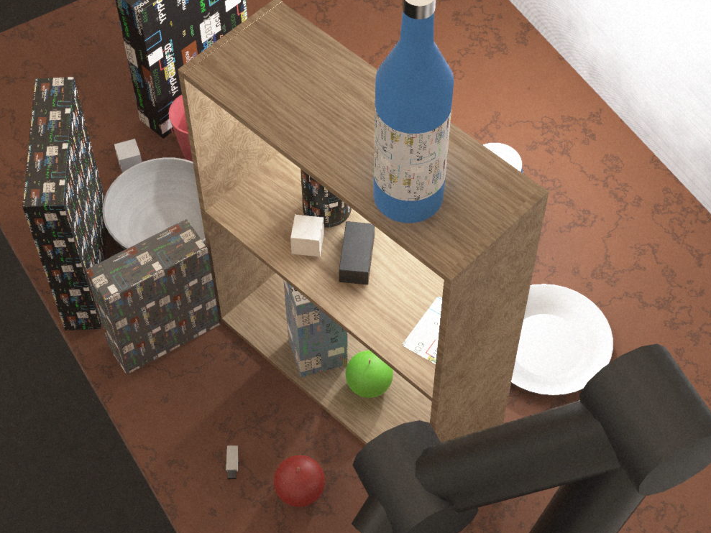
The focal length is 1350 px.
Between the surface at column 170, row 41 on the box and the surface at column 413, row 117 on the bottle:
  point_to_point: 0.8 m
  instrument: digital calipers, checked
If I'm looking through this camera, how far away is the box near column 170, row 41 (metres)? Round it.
1.9 m

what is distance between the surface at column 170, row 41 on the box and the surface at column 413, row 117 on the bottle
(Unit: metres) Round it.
0.8 m

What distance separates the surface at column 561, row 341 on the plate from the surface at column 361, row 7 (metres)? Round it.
0.7 m

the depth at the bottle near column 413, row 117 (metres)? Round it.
1.2 m

